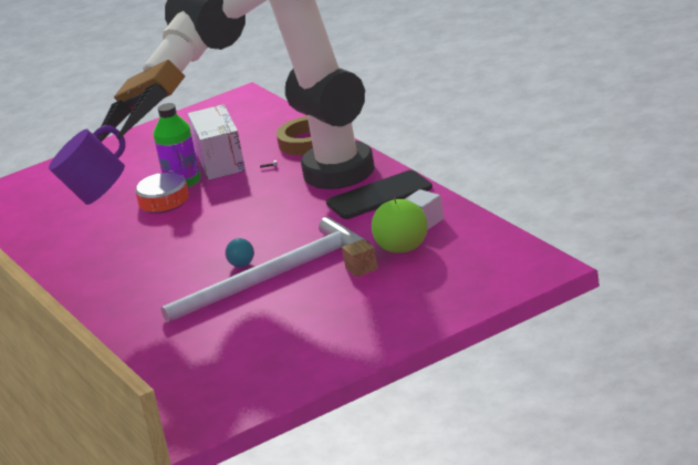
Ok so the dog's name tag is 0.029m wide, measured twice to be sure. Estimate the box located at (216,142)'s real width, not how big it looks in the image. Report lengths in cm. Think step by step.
Depth ≈ 313.4 cm
Opposite edges: (194, 147), (238, 136)
Size in pixels = √((238 − 194)² + (147 − 136)²) = 45 px
Focal length ≈ 1880 px
Actual size = depth × size in pixels / focal length = 313.4 × 45 / 1880 = 7.5 cm
